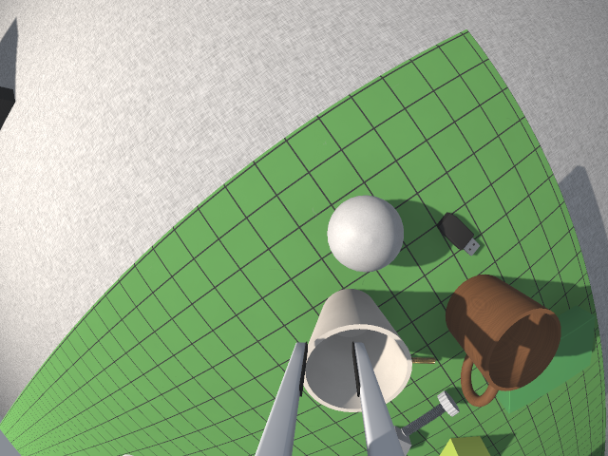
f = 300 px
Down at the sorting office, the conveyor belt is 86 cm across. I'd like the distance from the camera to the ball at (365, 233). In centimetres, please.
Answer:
Looks like 17.9 cm.
